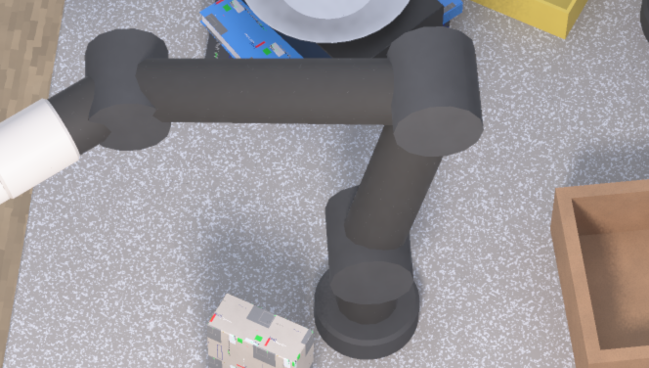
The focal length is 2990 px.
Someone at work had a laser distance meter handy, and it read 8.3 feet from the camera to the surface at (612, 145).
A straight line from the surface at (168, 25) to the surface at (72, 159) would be 1.1 feet long.
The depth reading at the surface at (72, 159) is 7.5 feet.
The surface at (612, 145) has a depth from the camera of 8.3 feet.
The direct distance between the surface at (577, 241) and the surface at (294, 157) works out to 0.9 feet.
